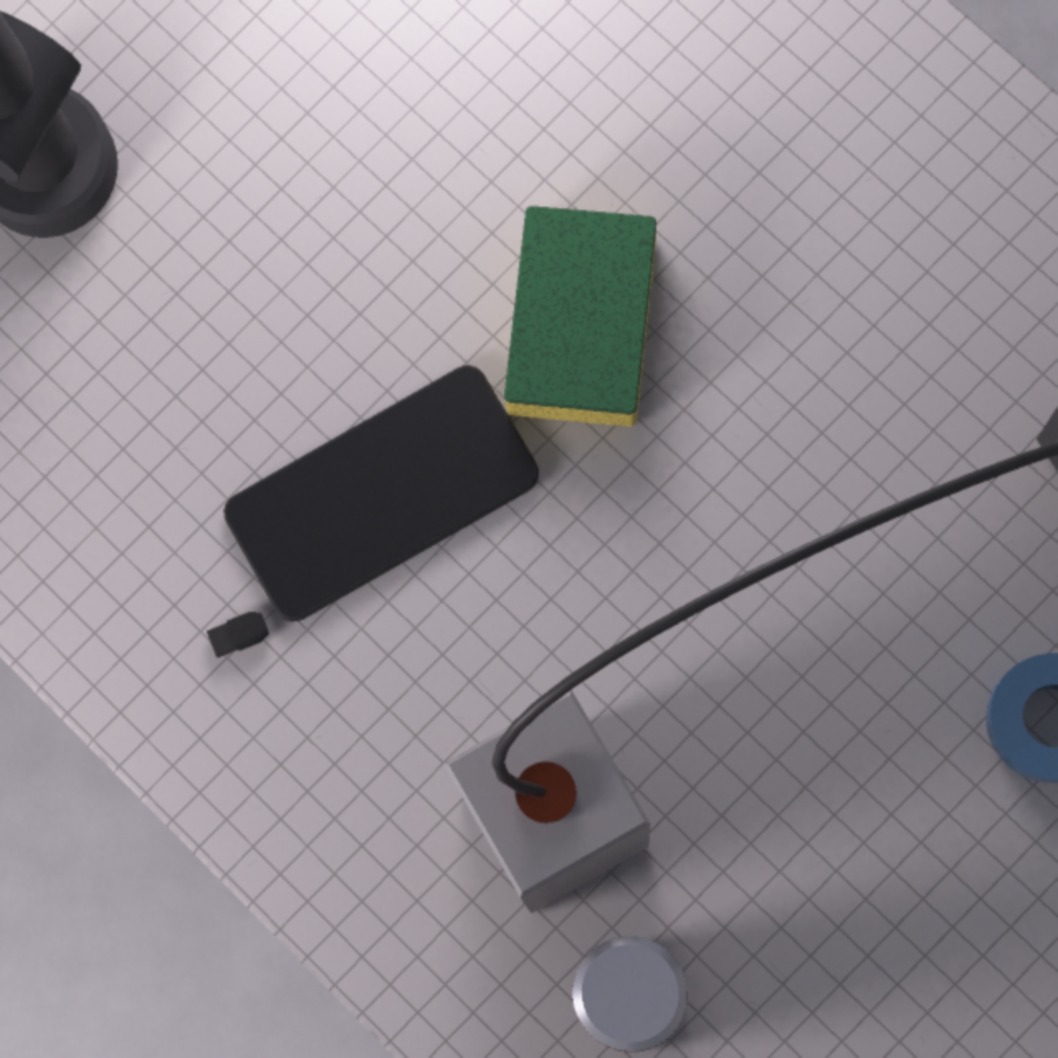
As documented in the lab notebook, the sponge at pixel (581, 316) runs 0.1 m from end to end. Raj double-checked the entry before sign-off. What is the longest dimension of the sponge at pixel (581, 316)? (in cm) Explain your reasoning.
Actual span: about 10.0 cm (as stated)
So the length is 10.0 cm.
